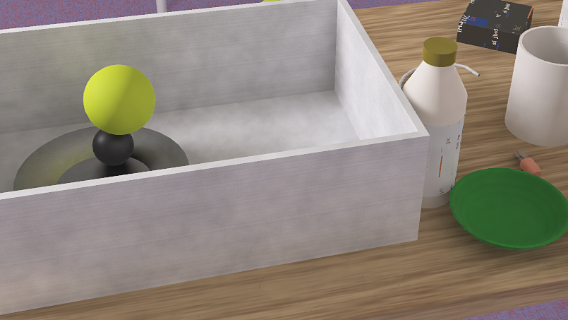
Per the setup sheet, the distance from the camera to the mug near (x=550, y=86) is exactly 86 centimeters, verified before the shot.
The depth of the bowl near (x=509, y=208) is 82 centimeters.
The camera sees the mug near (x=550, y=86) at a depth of 86 centimeters.
